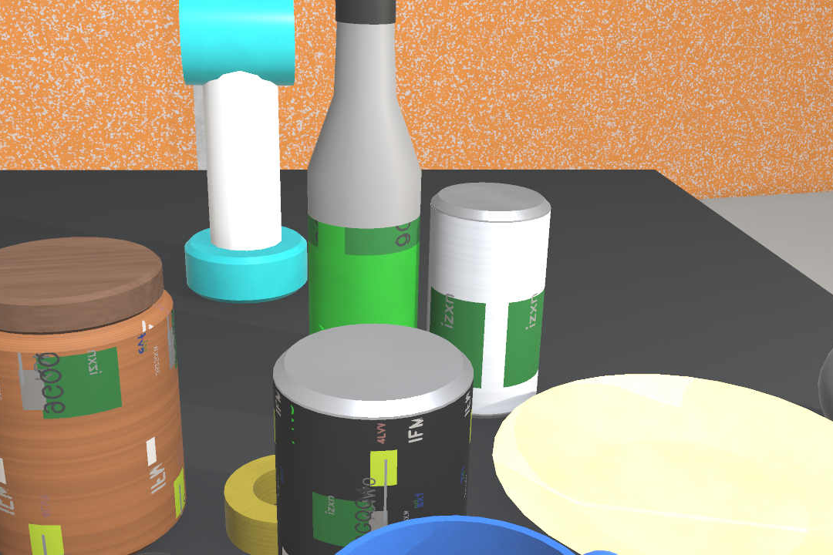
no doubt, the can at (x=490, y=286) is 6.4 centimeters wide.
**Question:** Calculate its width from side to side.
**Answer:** The true width of the can at (x=490, y=286) is 6.4 centimeters.

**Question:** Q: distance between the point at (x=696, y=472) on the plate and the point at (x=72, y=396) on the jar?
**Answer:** The segment joining the point at (x=696, y=472) on the plate and the point at (x=72, y=396) on the jar has a length of 29.9 centimeters.

